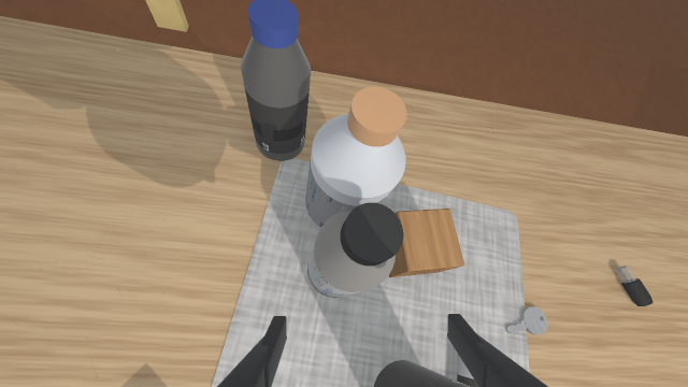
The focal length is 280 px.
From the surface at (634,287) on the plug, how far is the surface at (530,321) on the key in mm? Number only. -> 132
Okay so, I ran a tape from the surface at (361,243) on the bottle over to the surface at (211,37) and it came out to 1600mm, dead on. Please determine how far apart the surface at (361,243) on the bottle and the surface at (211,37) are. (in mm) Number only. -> 1600
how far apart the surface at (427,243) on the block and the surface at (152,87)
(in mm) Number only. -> 321
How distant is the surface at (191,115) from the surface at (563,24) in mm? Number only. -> 2580
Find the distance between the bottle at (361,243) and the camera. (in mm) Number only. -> 136
